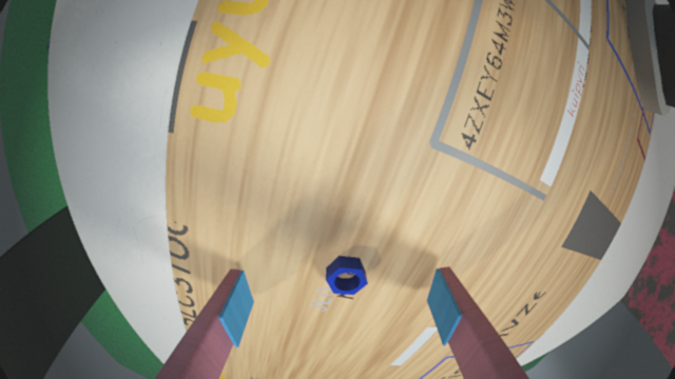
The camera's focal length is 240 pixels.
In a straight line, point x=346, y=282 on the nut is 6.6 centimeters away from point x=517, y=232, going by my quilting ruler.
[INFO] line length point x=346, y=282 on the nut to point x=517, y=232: 6.6 centimeters
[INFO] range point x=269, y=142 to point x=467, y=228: 6.5 centimeters
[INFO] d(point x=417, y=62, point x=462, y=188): 3.7 centimeters
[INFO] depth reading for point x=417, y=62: 4.9 centimeters
